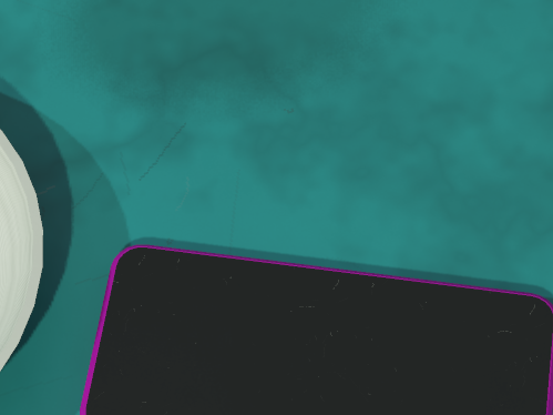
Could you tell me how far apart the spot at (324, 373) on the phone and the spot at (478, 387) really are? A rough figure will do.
roughly 2 in
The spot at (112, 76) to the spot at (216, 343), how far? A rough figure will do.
I get 4 in.
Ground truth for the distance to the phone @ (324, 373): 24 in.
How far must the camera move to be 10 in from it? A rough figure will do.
That comes to 14 in.
